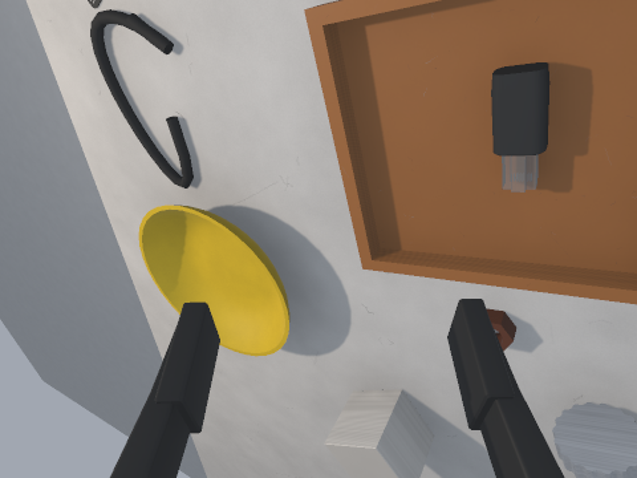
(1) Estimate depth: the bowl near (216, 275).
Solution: 0.32 meters.
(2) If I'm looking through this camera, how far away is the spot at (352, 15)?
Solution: 0.15 meters.
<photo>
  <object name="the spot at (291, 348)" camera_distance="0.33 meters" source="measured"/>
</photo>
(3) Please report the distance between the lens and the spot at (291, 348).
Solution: 0.33 meters.
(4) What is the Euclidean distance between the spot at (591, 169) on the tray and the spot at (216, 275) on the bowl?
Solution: 0.25 meters.
